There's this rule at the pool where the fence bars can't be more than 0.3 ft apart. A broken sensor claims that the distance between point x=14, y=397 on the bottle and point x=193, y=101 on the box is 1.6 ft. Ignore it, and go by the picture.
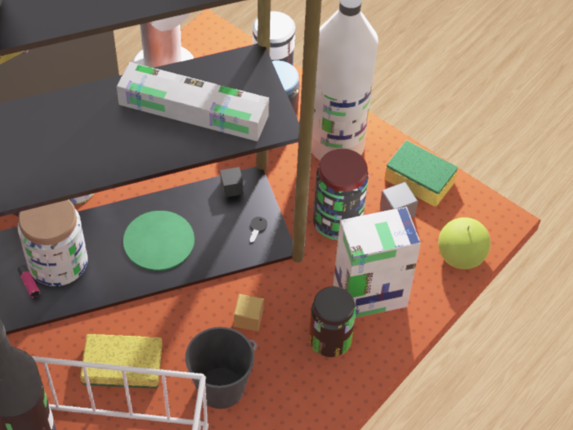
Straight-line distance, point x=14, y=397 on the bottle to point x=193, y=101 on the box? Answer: About 1.4 ft, straight-line.
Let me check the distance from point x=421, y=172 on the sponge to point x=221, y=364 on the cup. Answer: approx 1.4 ft
